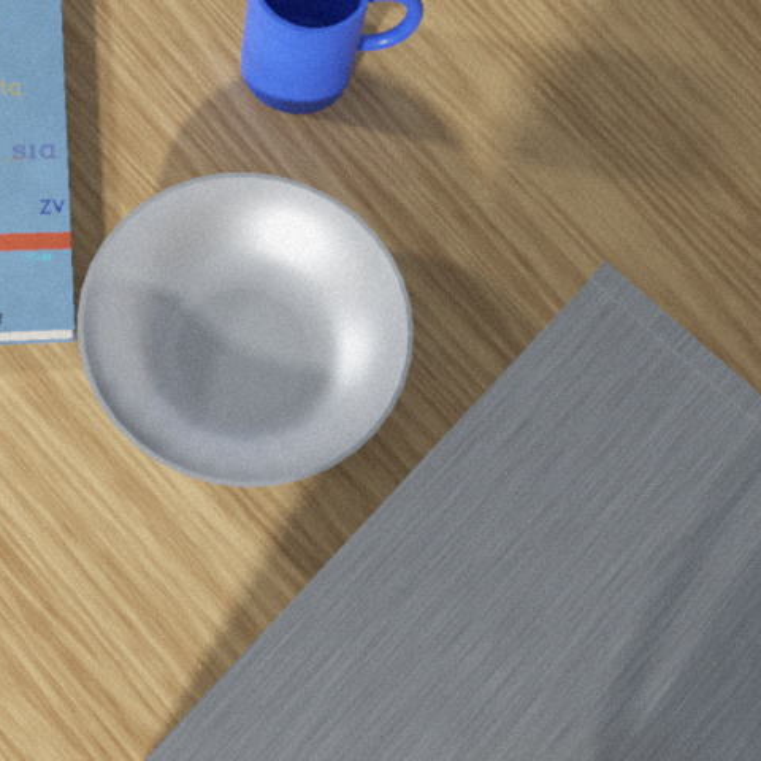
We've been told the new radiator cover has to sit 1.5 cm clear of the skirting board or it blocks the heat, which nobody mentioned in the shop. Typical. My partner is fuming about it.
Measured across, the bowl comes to 18.4 cm.
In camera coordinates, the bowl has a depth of 104.2 cm.
